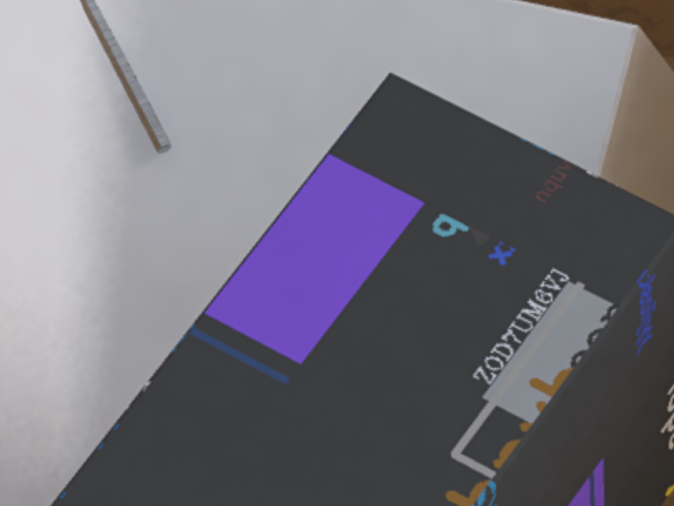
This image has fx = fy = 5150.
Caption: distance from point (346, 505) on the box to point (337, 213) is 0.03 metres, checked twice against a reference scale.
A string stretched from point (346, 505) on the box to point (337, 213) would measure 0.03 metres.
